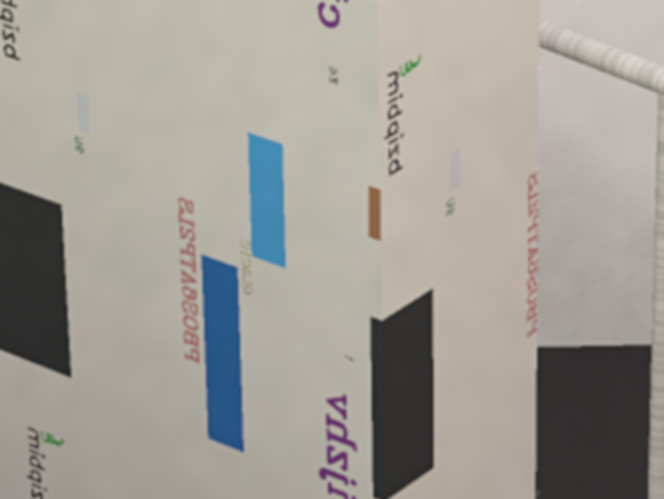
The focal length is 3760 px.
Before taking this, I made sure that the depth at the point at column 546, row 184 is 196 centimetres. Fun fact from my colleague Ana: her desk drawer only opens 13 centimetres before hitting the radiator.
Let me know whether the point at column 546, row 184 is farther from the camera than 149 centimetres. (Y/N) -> Y
